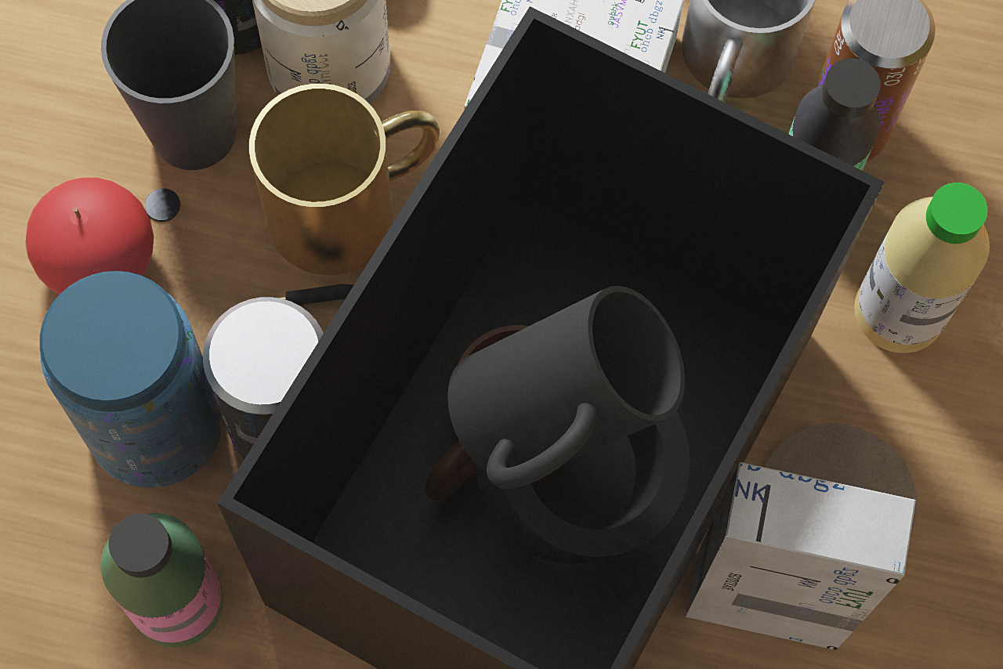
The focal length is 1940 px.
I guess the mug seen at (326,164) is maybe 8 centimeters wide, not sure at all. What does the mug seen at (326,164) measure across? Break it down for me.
Depth ≈ 111.7 cm
Endpoints: (252, 127), (391, 206)
Apparent span = sqrt((391 - 252)^2 + (206 - 127)^2) = 160 px
Physical span = depth * apparent span / focal length = 111.7 * 160 / 1940 = 9.2 cm
